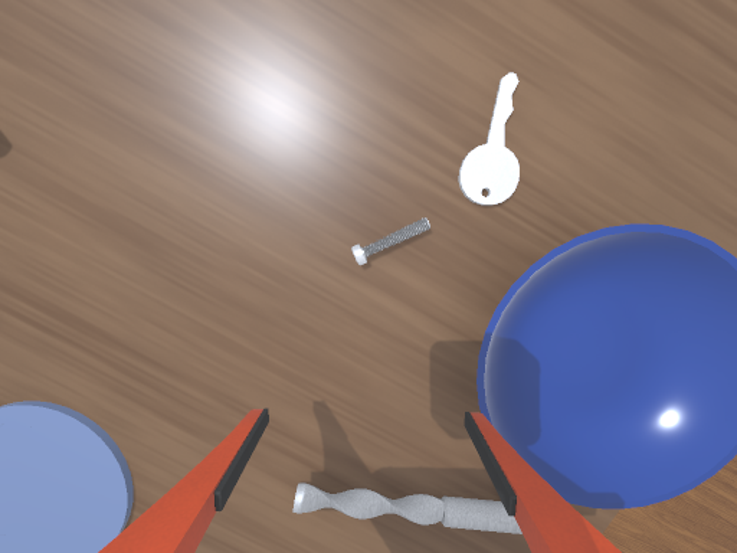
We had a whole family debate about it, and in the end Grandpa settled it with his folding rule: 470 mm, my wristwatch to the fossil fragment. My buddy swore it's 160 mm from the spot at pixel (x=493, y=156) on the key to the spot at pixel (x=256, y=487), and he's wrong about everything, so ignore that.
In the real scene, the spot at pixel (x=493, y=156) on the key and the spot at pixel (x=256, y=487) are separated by 199 mm, point to point.
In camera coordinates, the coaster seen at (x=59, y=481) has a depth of 158 mm.
